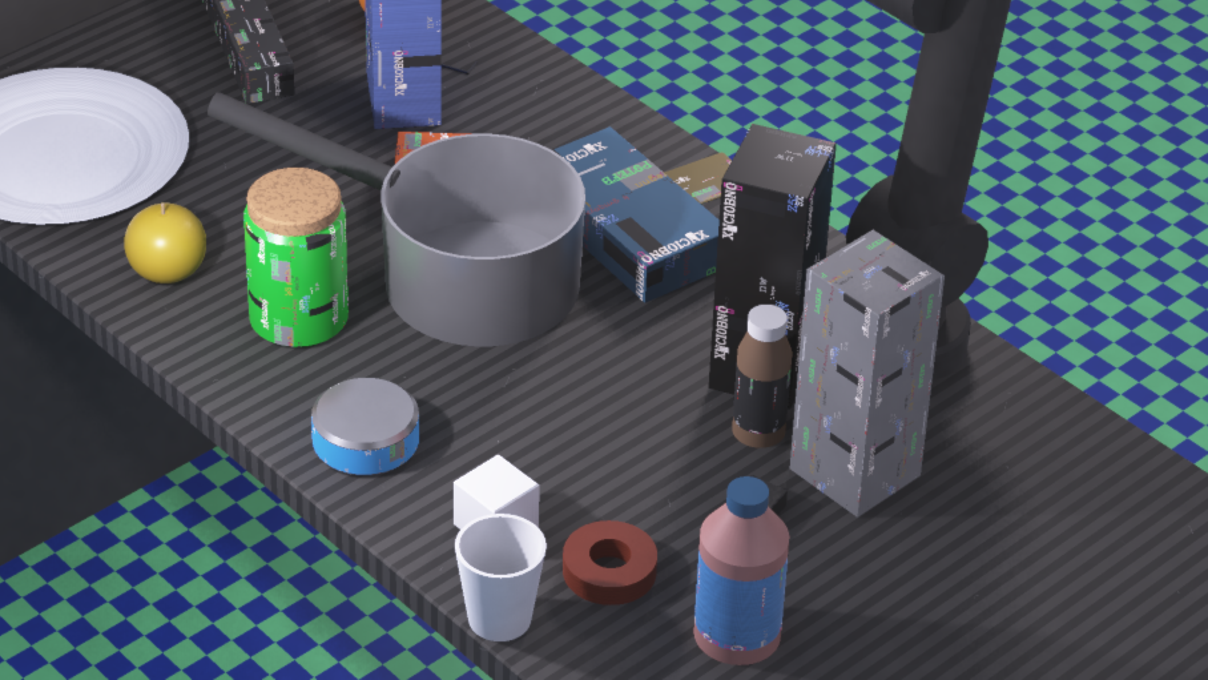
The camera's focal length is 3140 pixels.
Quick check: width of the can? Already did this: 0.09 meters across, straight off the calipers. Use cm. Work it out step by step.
Real size ≈ 9.0 cm (as stated)
So the width is 9.0 cm.
